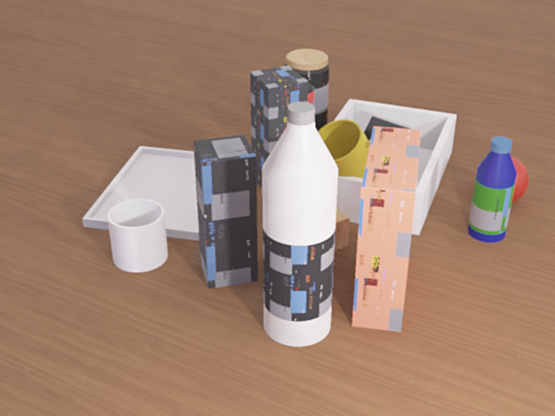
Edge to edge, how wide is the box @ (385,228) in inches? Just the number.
2.5
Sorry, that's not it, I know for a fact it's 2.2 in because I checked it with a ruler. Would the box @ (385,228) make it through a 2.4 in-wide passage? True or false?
true
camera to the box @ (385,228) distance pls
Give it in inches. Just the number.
33
